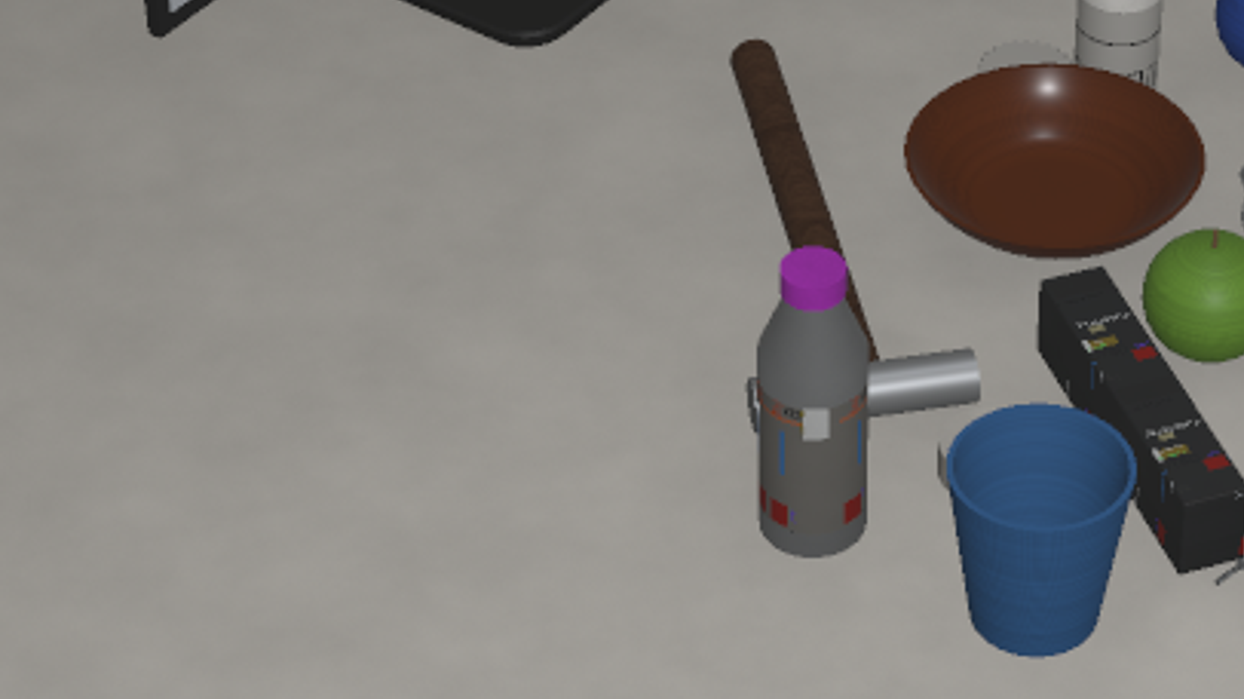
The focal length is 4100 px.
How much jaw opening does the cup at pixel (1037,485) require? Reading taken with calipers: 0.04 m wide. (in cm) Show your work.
Real size ≈ 4.0 cm (given)
There's nothing to calculate: the width is 4.0 cm.
